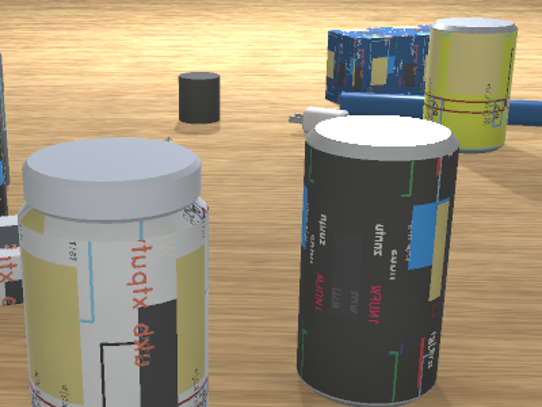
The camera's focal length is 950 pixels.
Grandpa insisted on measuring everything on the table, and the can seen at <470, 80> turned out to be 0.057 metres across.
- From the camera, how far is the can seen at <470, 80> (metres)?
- 0.656 metres
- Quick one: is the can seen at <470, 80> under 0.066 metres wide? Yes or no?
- yes
